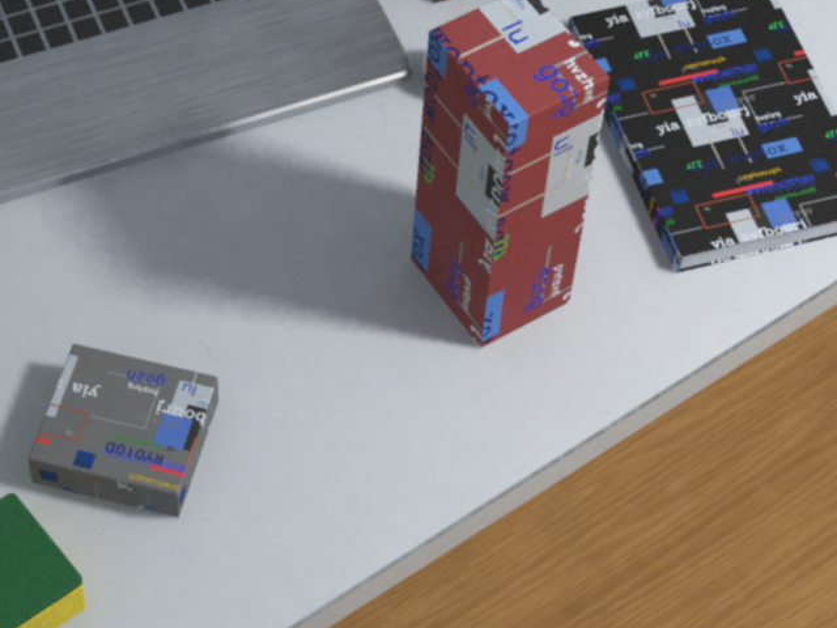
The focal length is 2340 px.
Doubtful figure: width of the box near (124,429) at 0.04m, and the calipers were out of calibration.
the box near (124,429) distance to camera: 1.34m
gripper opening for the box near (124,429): 0.09m
